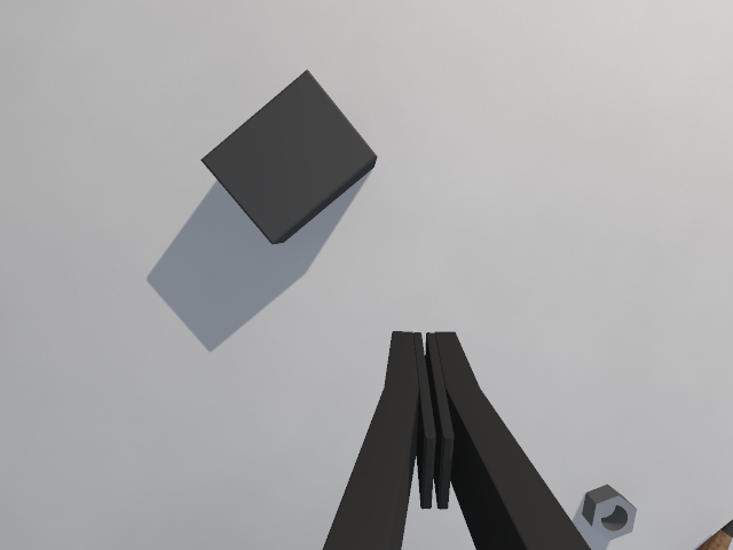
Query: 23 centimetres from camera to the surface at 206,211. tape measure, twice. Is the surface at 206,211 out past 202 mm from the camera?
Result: yes
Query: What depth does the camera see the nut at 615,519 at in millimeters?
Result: 245 mm
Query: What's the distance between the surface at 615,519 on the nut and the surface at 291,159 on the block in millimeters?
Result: 240 mm
